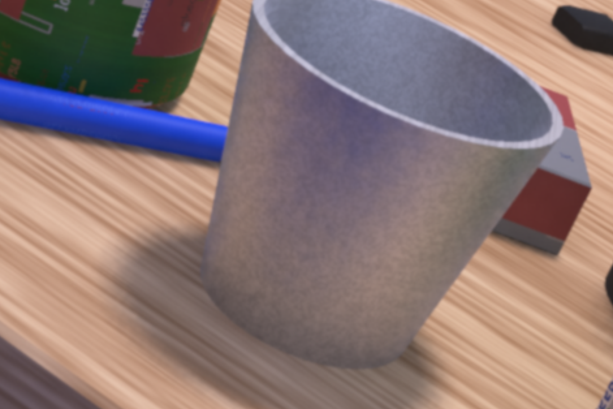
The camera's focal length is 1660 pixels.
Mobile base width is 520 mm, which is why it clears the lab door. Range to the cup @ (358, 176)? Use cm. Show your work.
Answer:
Physical size ≈ 7.2 cm
Opposite edges: (226, 132), (487, 236)
Size in the image = √((487 - 226)² + (236 - 132)²) = 281 px
Depth = focal length × physical size / size in the image = 1660 × 7.2 / 281 = 42.5 cm
